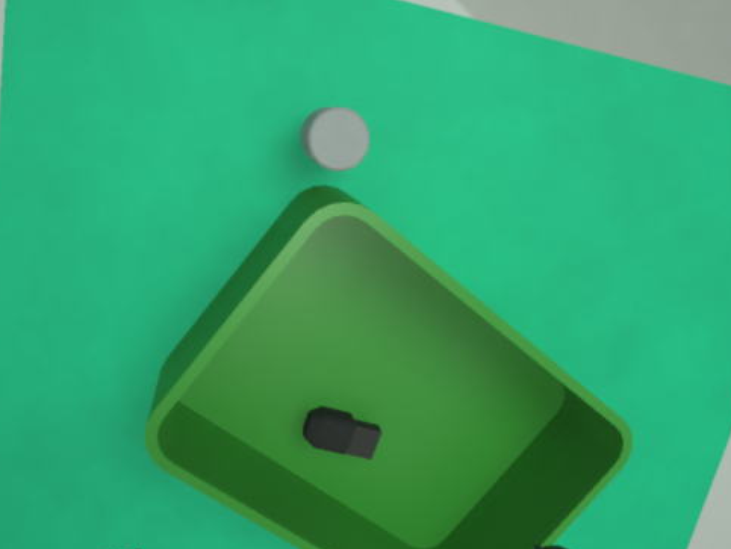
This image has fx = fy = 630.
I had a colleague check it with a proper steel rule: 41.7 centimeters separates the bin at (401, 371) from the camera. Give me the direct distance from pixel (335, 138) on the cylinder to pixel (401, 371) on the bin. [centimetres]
roughly 16.4 centimeters
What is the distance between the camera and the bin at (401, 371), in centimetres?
41.7 centimeters
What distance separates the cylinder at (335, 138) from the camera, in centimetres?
roughly 33.3 centimeters
